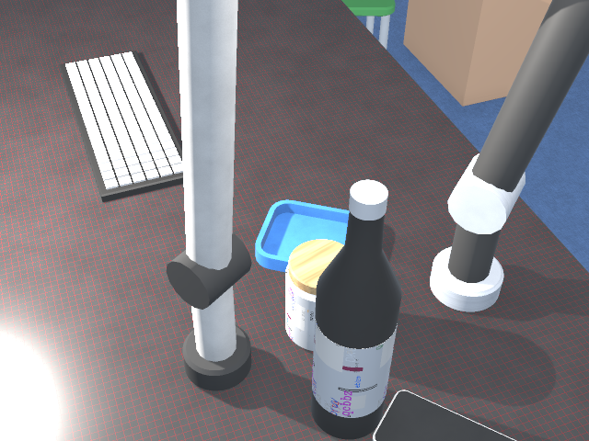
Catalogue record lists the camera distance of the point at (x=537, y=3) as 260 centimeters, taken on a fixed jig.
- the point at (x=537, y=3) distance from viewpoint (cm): 260
